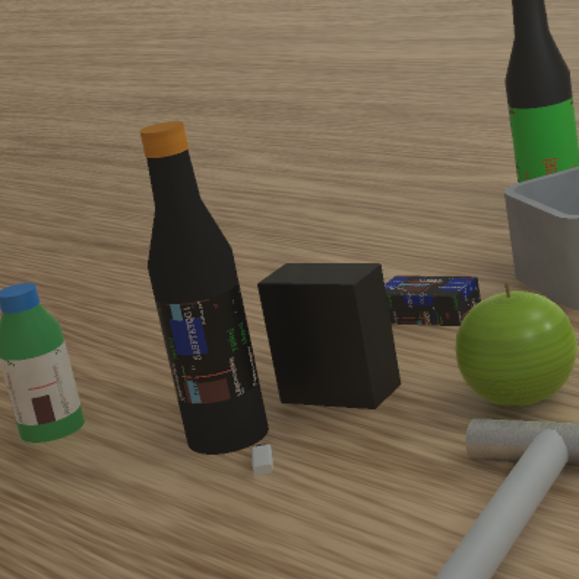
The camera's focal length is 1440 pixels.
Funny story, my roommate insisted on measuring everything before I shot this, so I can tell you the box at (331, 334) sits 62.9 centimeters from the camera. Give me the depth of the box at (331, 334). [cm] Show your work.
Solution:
Depth ≈ 62.9 cm (as stated)
There's nothing to calculate: the depth is 62.9 cm.
